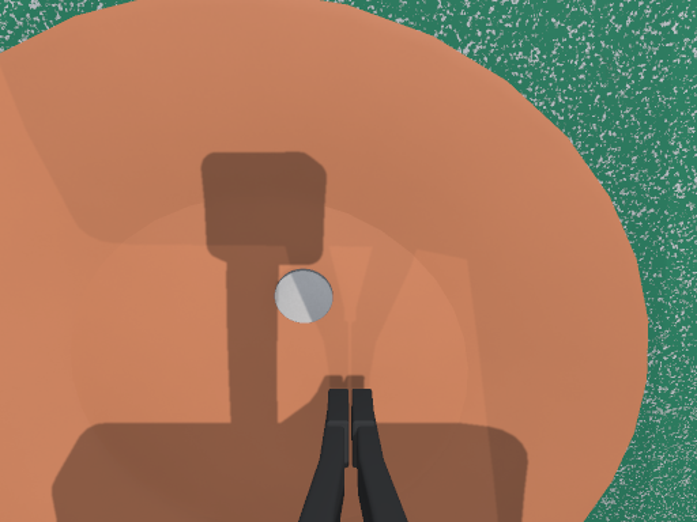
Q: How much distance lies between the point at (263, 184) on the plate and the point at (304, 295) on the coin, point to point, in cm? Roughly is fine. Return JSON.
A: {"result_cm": 4}
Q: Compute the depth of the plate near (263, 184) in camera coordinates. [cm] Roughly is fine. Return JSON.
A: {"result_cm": 13}
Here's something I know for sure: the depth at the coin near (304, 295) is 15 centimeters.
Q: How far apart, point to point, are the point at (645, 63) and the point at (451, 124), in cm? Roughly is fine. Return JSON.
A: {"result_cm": 6}
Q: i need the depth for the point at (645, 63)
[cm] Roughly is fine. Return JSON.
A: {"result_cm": 13}
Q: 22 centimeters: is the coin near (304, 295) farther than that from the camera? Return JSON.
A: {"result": false}
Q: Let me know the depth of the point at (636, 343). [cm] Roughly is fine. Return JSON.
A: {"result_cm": 14}
